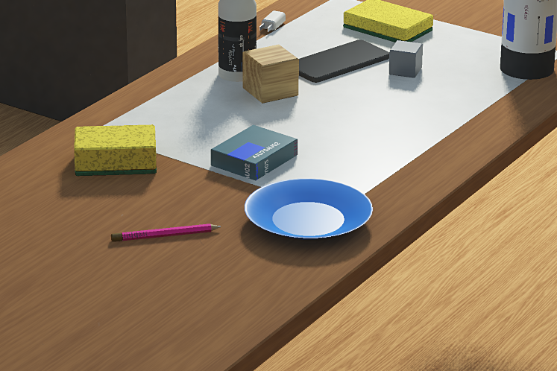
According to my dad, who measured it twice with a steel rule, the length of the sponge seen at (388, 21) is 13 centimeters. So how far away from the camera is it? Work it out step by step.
True size = 13.0 cm (as stated)
Opposite edges: (347, 10), (428, 32)
Apparent size = √((428 − 347)² + (32 − 10)²) = 84 px
Focal length ≈ 1930 px
Distance = focal length × true size ÷ apparent size = 1930 × 13.0 ÷ 84 = 298.7 cm
